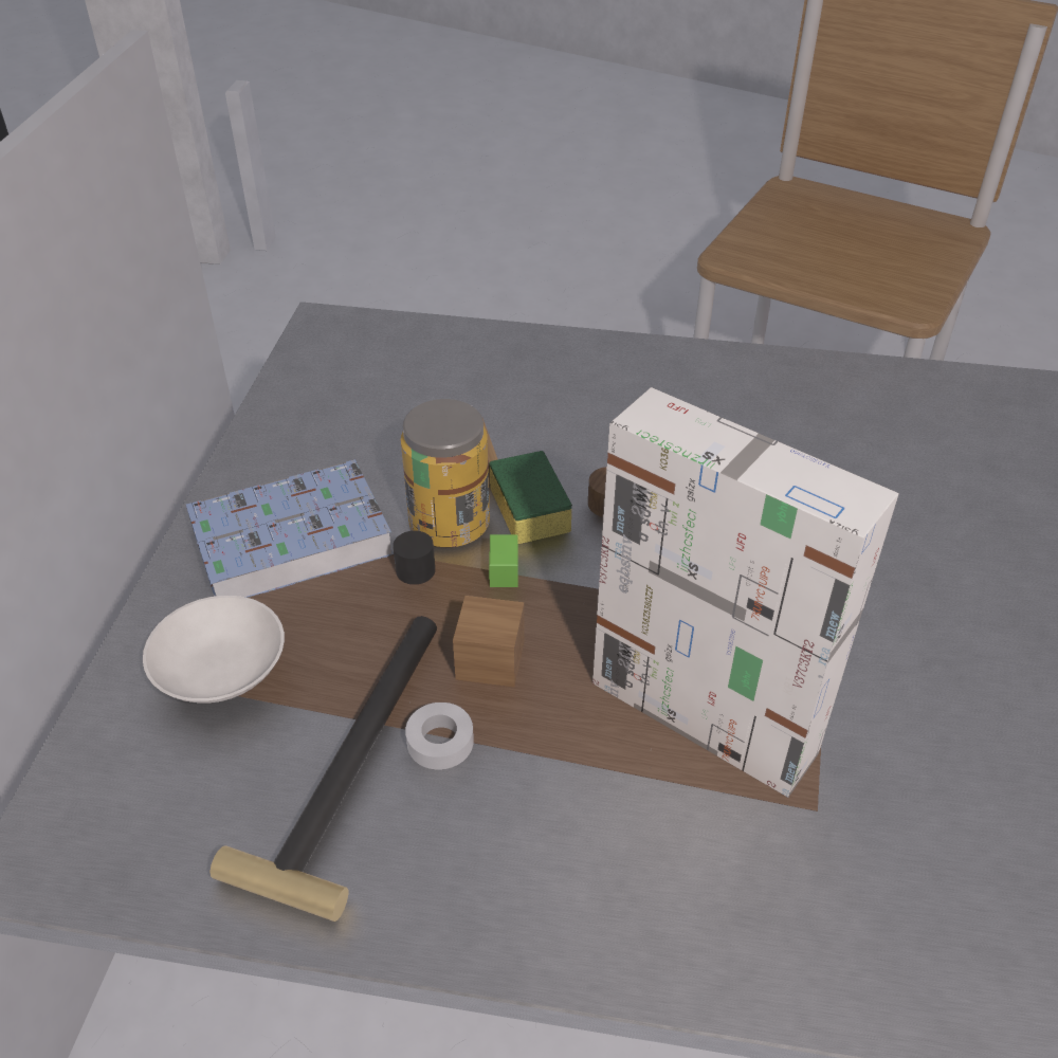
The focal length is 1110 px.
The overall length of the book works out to 188 mm.
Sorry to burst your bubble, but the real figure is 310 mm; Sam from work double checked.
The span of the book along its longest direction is 310 mm.
